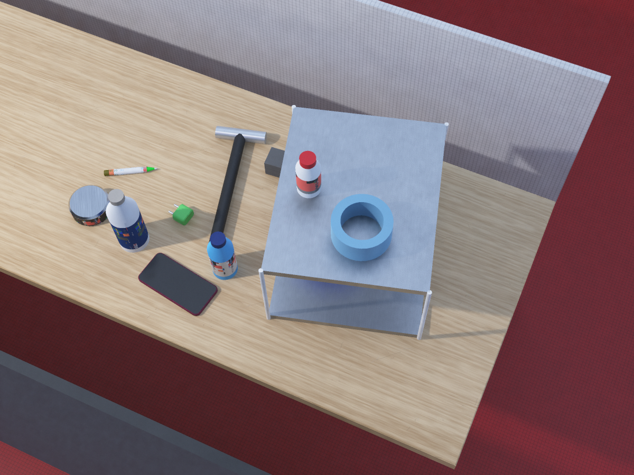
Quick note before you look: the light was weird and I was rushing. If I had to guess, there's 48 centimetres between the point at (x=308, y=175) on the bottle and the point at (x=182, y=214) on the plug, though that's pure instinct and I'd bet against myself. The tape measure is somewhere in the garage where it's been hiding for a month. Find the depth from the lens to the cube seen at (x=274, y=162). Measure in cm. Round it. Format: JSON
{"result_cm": 186}

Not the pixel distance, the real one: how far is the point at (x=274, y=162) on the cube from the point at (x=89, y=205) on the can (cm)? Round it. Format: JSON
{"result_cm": 40}

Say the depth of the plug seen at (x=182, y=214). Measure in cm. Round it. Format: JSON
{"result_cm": 183}

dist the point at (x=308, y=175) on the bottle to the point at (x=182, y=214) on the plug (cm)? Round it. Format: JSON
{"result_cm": 38}

